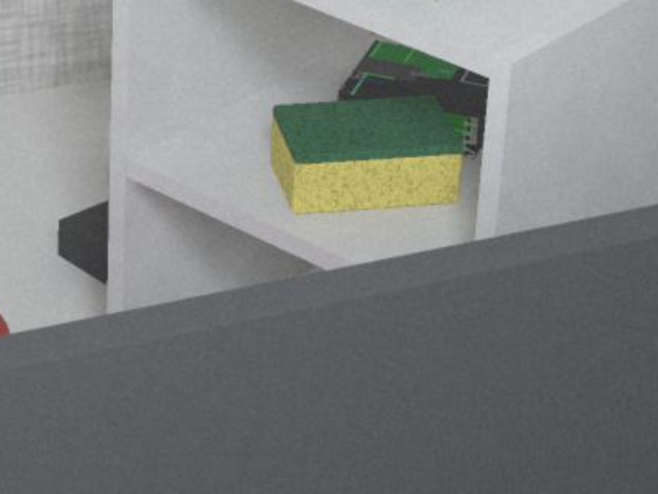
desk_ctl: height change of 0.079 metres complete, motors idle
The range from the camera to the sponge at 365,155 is 1.6 metres.
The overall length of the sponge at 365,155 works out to 0.1 metres.
